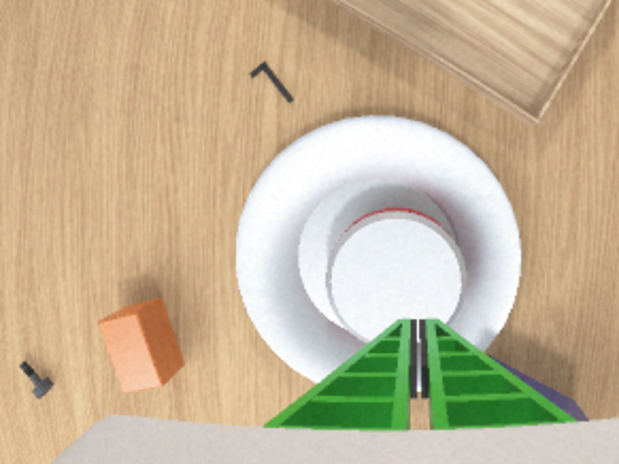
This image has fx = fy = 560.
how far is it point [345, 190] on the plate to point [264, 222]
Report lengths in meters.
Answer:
around 0.056 m
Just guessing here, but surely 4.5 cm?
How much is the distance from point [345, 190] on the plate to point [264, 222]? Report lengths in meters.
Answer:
around 0.056 m
